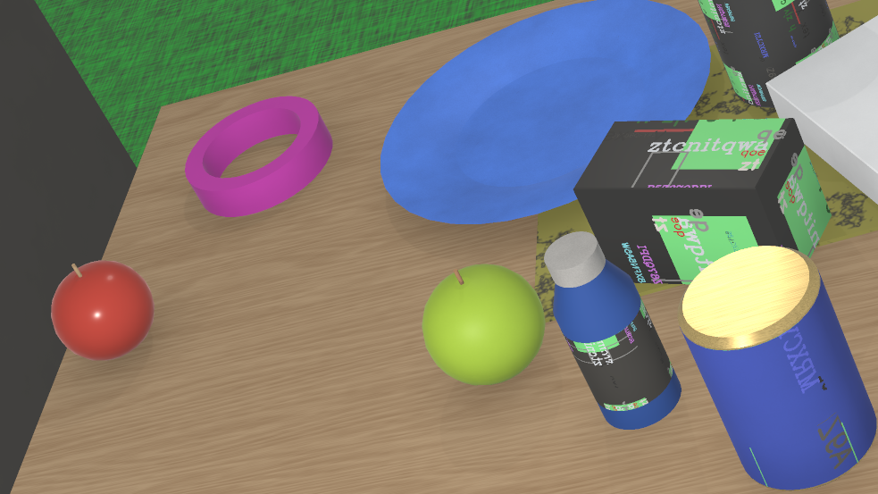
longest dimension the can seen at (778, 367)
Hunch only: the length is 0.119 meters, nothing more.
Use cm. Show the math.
Distance ≈ 113.7 cm
Endpoints: (731, 254), (823, 484)
Apparent span = sqrt((823 - 731)^2 + (484 - 254)^2) = 248 px
Focal length ≈ 2250 px
True span = distance * apparent span / focal length = 113.7 * 248 / 2250 = 12.5 cm
